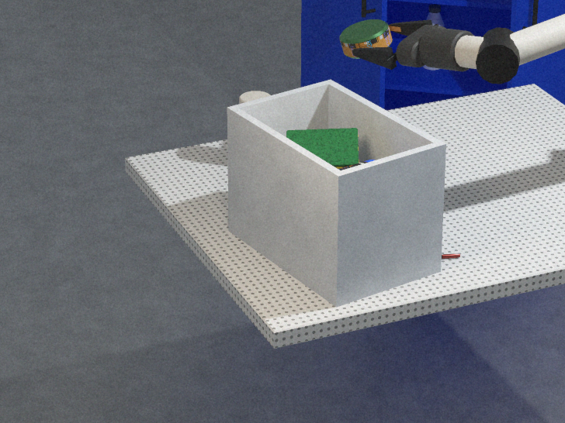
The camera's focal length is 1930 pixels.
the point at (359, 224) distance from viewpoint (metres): 2.87
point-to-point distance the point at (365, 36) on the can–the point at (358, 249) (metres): 0.47
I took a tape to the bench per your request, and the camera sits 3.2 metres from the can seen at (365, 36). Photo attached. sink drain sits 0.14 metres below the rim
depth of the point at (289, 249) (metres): 2.98
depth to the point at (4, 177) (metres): 4.85
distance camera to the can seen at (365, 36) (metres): 3.2
